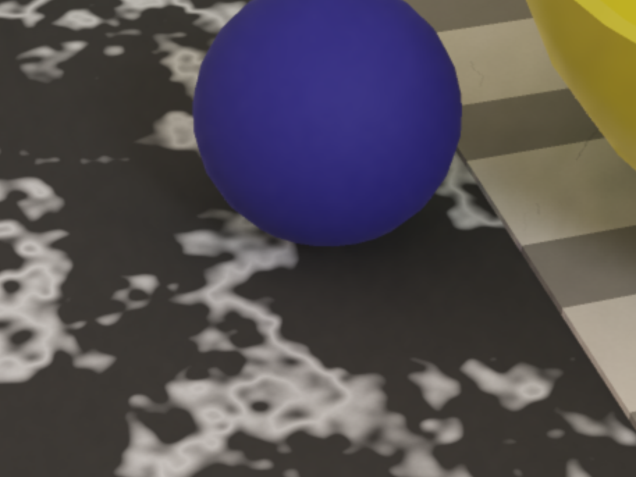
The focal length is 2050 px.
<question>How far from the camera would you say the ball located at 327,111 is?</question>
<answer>Approximately 283 mm.</answer>
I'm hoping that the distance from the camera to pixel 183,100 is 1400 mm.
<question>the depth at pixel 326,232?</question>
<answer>It's 295 mm away.</answer>
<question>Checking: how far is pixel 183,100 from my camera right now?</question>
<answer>About 343 mm from the camera.</answer>
